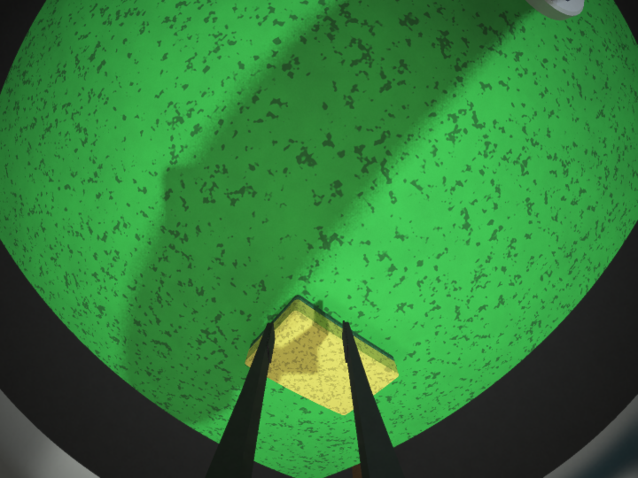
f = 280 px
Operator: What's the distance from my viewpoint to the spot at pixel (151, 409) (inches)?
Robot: 48 inches.
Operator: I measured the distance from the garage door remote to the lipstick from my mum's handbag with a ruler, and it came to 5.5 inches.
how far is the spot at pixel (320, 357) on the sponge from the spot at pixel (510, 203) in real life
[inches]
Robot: 7 inches.
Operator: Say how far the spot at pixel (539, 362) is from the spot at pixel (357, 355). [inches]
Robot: 64 inches.
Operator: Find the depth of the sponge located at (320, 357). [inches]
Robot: 8 inches.
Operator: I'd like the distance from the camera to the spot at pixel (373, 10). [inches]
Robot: 6 inches.
